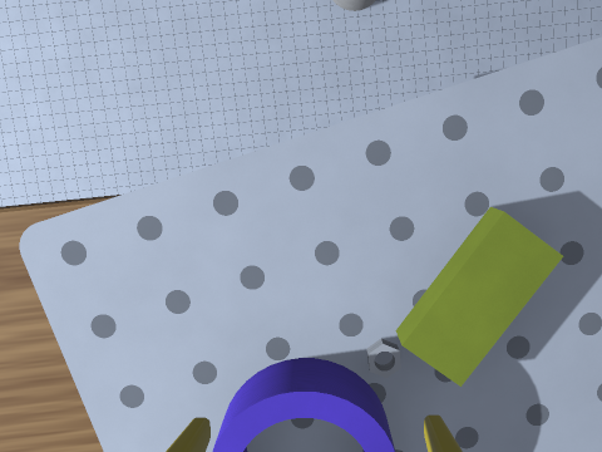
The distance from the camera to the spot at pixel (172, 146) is 0.941 m.
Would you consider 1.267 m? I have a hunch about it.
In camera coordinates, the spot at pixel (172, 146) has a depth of 0.941 m.
